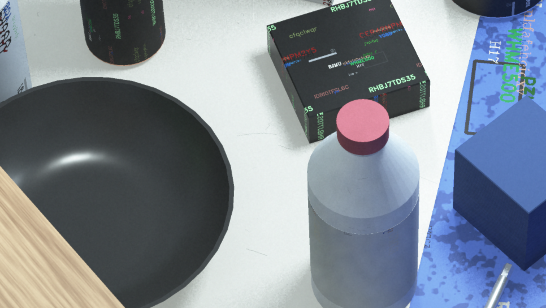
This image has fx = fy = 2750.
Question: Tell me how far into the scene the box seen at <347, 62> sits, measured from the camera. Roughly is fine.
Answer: 1.8 meters

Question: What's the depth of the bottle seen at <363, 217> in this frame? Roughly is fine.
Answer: 1.6 meters

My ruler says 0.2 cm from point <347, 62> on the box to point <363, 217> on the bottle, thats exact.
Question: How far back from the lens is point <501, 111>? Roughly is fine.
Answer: 1.8 meters

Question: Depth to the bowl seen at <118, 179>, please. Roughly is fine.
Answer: 1.7 meters

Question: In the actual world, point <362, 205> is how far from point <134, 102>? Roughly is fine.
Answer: 0.2 meters

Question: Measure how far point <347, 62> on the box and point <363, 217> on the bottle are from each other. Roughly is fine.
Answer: It looks closer to 0.2 meters, so I'd double-check that 0.2 cm.

